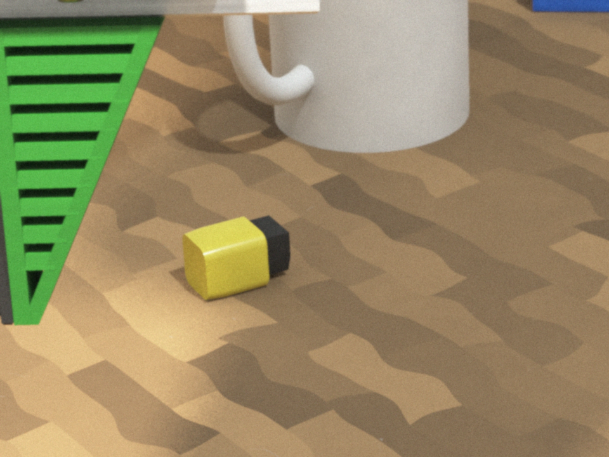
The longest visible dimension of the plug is 1.4 inches.
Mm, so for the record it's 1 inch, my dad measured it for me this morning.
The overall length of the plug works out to 1 inch.
